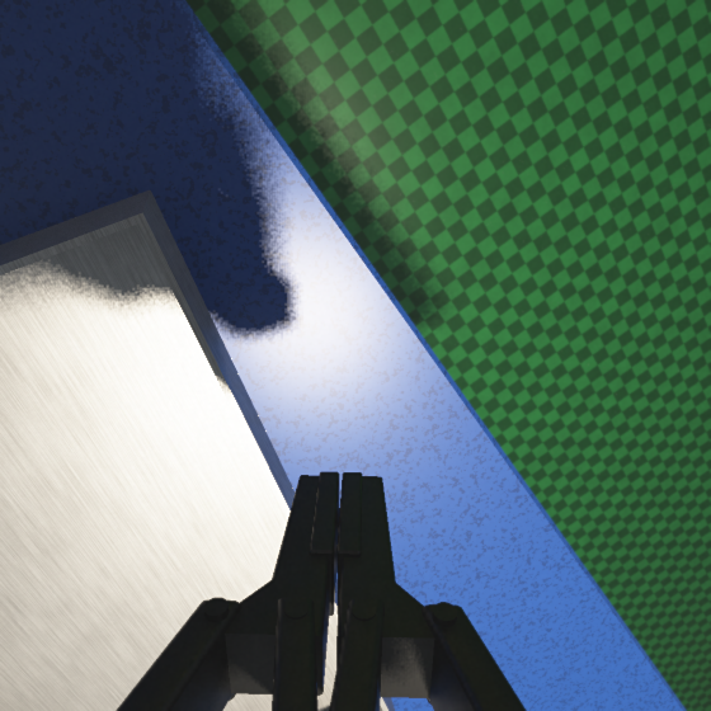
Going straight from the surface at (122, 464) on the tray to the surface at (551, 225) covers 105.7 centimeters.
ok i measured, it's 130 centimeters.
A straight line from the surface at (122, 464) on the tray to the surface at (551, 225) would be 130 centimeters long.
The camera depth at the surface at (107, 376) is 24.9 centimeters.
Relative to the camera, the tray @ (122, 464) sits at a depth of 26.7 centimeters.
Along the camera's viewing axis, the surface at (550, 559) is 36.8 centimeters out.
